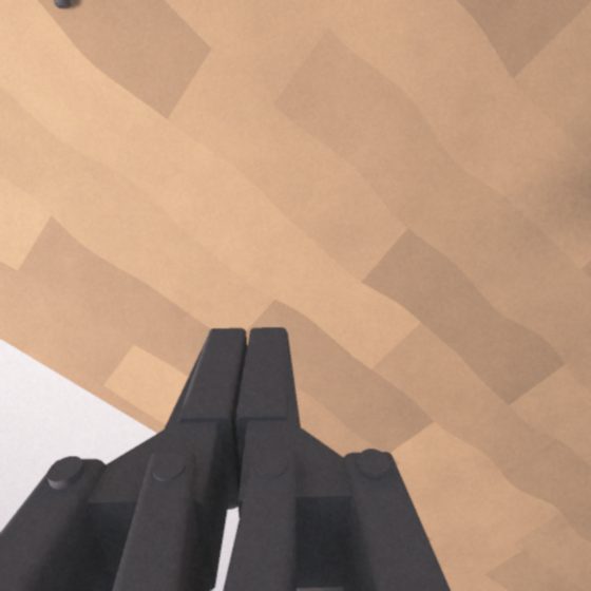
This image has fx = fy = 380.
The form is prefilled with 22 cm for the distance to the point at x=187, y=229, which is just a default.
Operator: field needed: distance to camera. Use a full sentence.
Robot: The point at x=187, y=229 has a depth from the camera of 24 cm.
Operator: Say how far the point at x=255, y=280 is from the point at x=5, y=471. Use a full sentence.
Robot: The straight-line distance between the point at x=255, y=280 and the point at x=5, y=471 is 143 cm.
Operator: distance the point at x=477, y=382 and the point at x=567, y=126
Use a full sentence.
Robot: A straight line from the point at x=477, y=382 to the point at x=567, y=126 would be 18 cm long.
